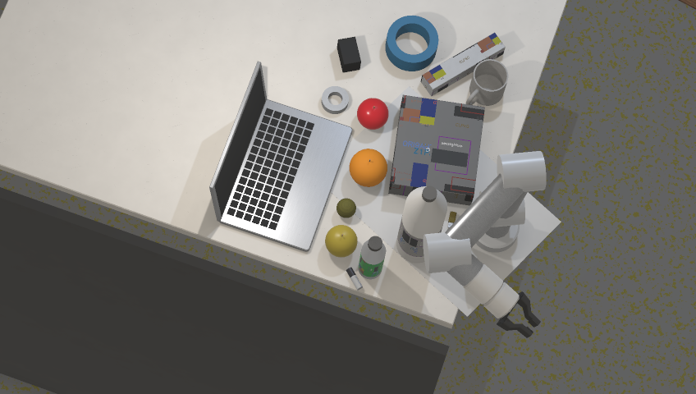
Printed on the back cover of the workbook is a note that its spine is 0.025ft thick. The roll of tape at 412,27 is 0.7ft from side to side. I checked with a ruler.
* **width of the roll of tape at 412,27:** 0.7ft
